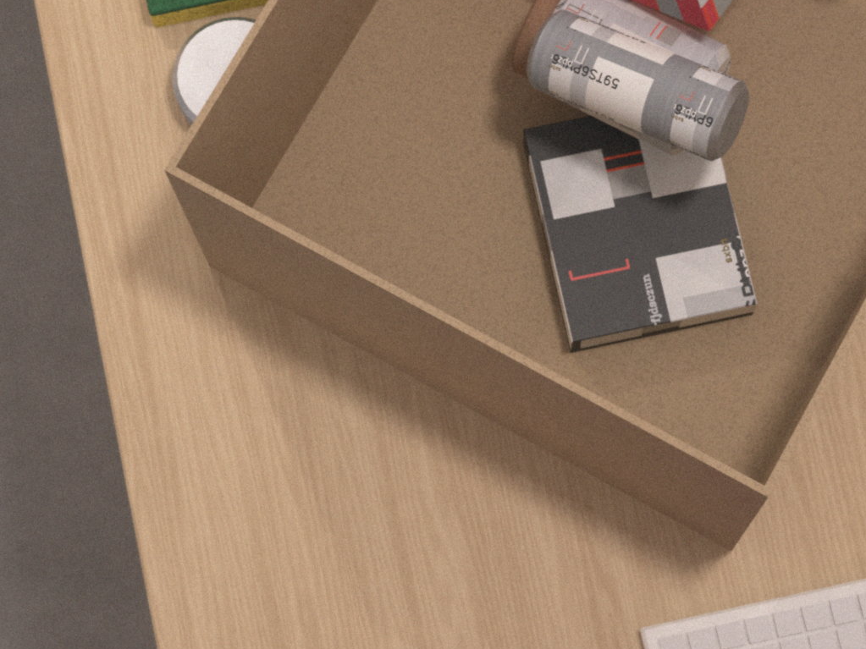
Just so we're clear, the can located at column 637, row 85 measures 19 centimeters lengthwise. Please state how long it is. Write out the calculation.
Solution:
Actual size = 19.0 cm (given)
There's nothing to calculate: the length is 19.0 cm.
